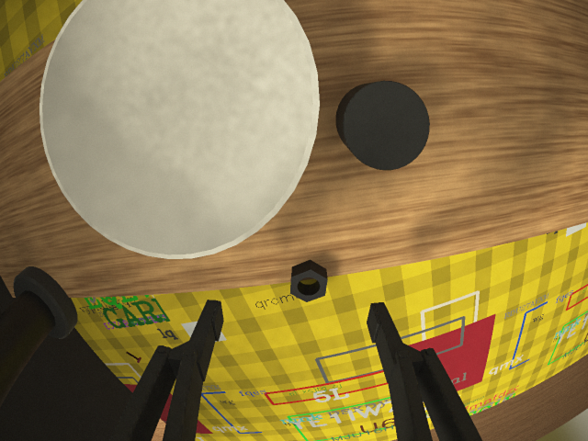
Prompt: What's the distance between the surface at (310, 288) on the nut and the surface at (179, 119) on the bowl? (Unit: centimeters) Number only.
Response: 15.1

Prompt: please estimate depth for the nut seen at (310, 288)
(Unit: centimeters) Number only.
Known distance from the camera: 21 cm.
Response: 21

